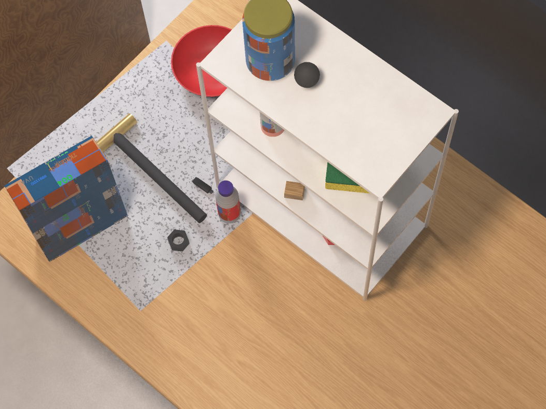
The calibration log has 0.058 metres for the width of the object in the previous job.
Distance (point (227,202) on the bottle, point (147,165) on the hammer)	0.2 metres
